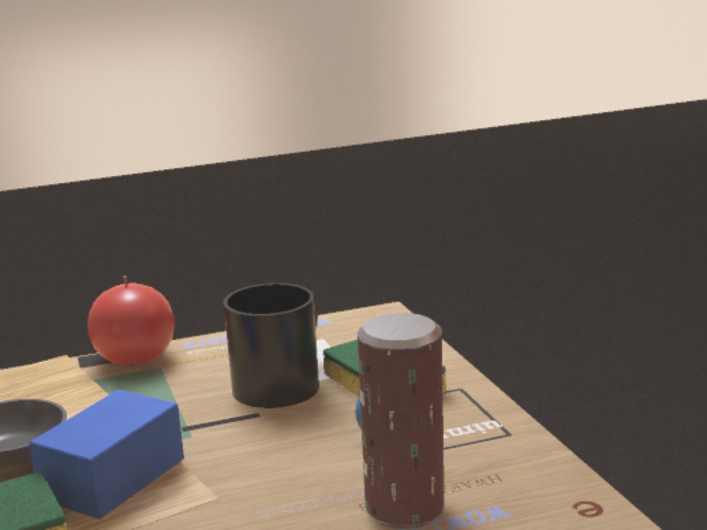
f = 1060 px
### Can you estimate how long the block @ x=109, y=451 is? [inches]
about 4.1 inches

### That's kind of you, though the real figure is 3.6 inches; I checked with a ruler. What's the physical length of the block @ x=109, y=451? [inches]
3.6 inches

